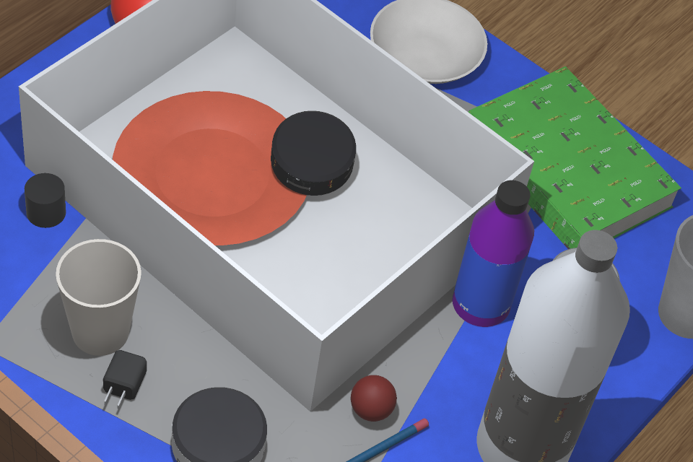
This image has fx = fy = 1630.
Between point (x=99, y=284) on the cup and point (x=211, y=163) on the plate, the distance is 0.21 m.
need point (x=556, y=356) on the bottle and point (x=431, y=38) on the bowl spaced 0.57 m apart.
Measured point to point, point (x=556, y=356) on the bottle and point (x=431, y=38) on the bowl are 0.59 m apart.
